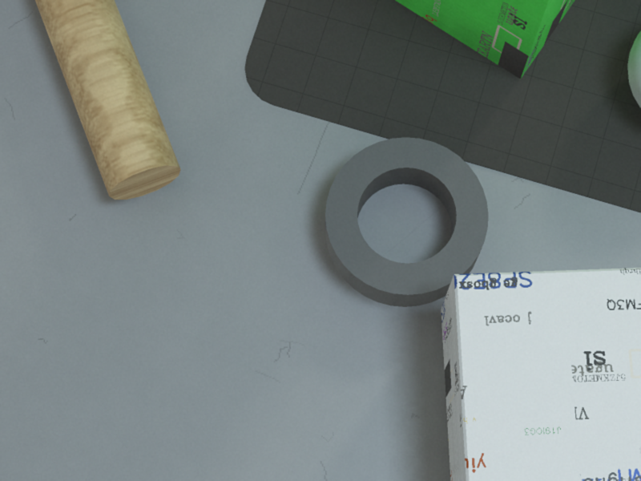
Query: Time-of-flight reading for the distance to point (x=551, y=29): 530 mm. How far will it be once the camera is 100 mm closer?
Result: 430 mm
